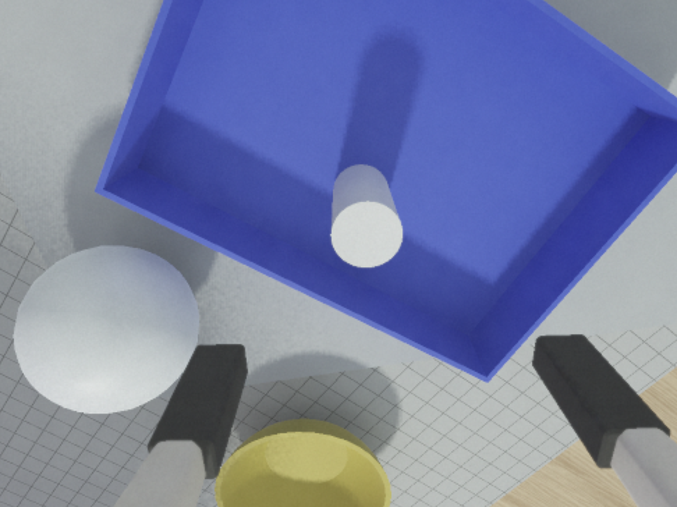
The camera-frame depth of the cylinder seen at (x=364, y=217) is 15 cm.
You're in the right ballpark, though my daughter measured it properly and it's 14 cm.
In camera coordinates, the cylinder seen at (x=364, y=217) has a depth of 14 cm.
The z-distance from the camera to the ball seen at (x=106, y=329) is 15 cm.
